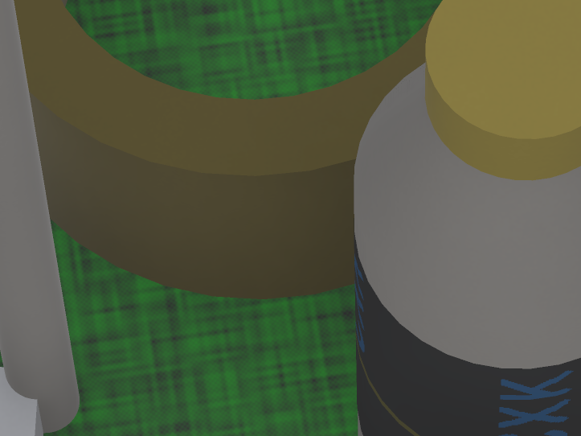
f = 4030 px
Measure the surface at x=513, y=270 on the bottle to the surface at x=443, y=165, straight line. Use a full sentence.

The straight-line distance between the surface at x=513, y=270 on the bottle and the surface at x=443, y=165 is 0.02 m.

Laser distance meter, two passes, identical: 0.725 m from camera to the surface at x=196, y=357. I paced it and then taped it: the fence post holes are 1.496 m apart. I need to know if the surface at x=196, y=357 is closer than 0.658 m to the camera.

Nope

